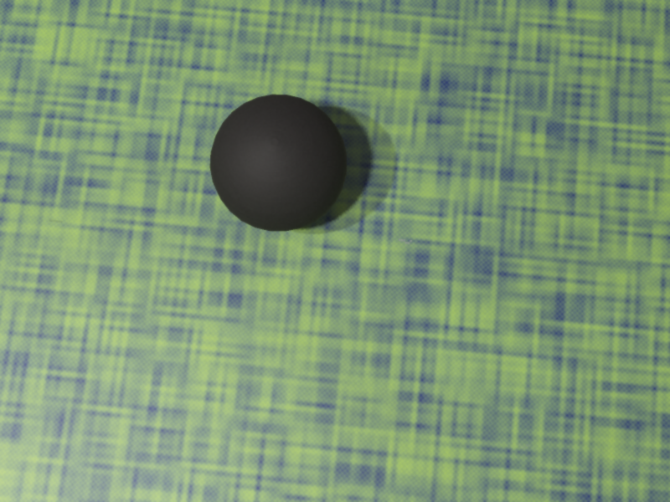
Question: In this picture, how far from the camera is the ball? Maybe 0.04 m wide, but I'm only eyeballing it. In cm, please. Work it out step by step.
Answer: Actual size ≈ 3.6 cm
Edges: (210, 163), (346, 163)
Size in the image = 346 − 210 = 136 px
Focal length ≈ 900 px
Depth = focal length × actual size ÷ size in the image = 900 × 3.6 ÷ 136 = 23.8 cm
